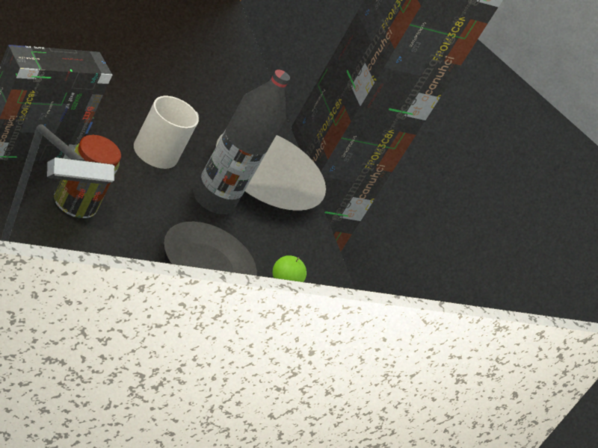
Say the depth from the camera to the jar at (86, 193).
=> 2.4 metres
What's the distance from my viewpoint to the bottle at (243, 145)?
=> 2.54 metres
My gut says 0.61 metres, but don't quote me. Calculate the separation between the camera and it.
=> 2.54 metres
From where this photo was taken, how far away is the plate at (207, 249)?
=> 2.54 metres
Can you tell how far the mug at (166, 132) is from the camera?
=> 2.61 metres
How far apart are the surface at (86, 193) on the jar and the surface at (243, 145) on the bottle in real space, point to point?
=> 0.31 metres
